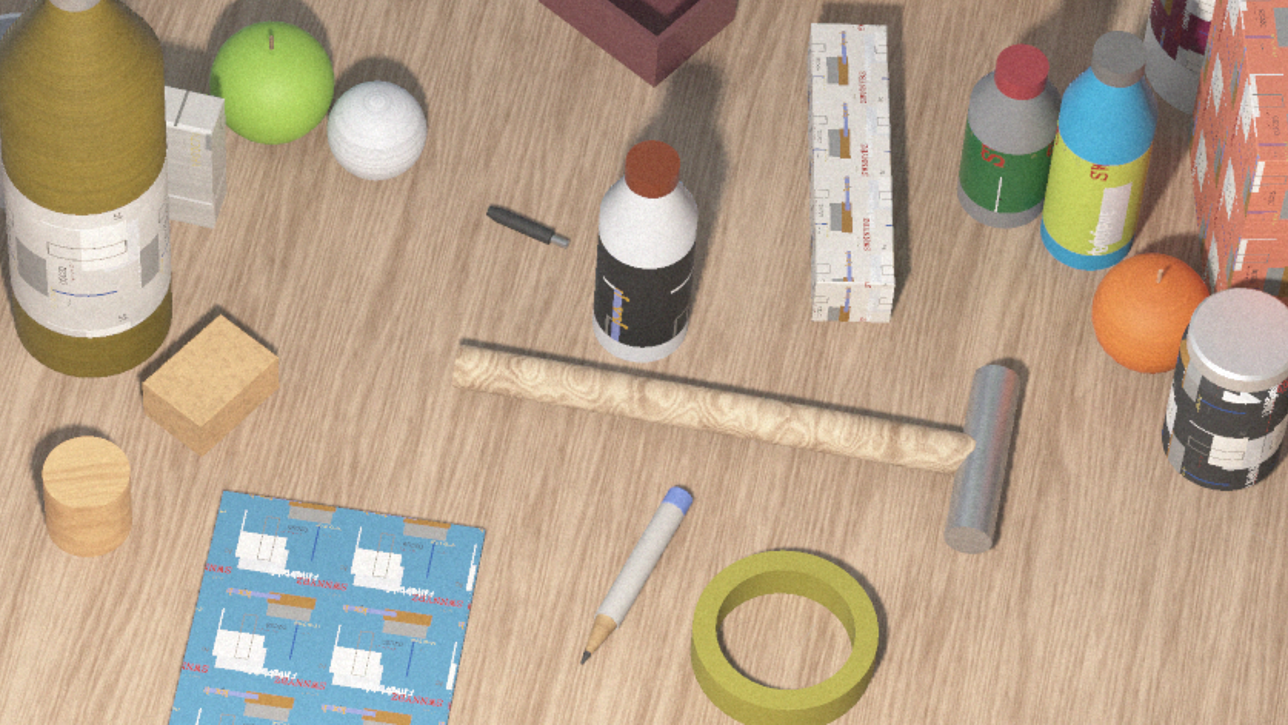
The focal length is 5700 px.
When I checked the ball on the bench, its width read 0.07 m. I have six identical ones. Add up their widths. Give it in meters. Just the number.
0.42
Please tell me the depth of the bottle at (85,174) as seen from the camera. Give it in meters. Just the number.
3.86
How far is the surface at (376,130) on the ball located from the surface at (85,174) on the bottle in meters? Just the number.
0.32
